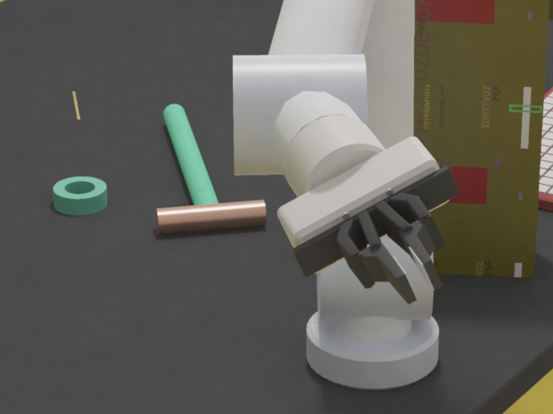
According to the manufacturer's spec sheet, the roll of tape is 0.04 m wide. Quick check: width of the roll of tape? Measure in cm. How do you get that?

True size: about 4.0 cm (given)
Answer: 4.0 cm
